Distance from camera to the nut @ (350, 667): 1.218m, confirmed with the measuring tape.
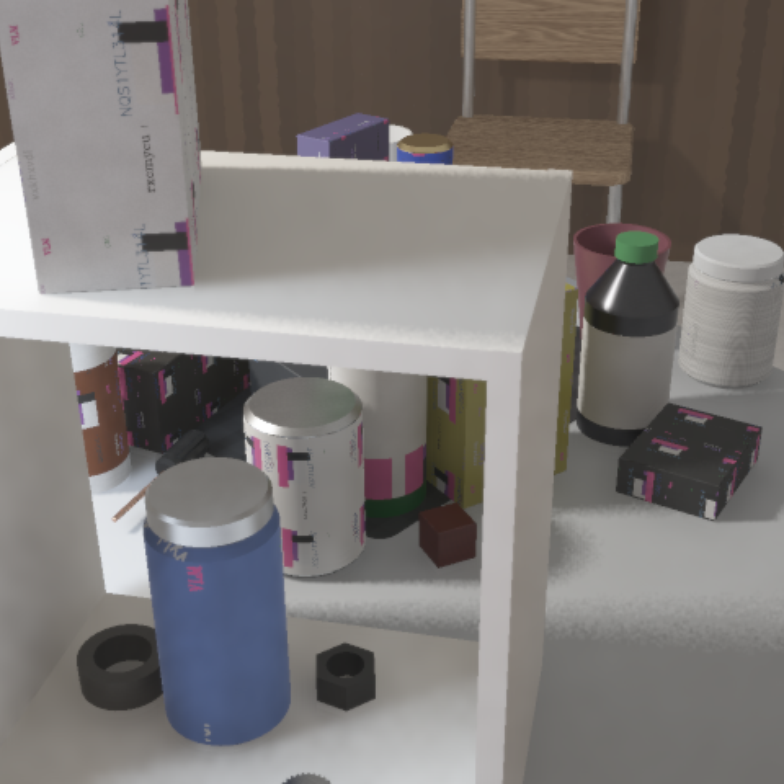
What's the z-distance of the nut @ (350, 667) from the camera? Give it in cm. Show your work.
Depth ≈ 121.8 cm (your figure)
Answer: 121.8 cm
